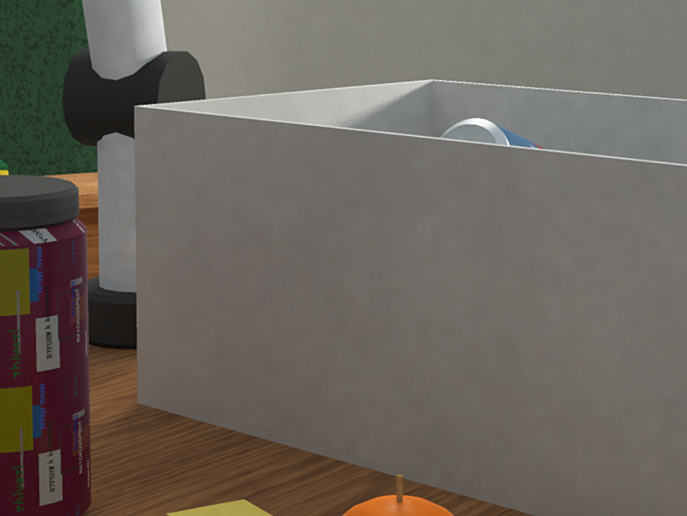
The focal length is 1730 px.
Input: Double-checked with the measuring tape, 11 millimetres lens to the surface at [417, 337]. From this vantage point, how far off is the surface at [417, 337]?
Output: I think there's been a mix-up: it looks like 838 millimetres, not 11 millimetres.
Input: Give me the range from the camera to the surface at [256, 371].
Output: 917 millimetres.
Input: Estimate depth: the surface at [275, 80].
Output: 3719 millimetres.
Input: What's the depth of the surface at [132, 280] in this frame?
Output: 1119 millimetres.
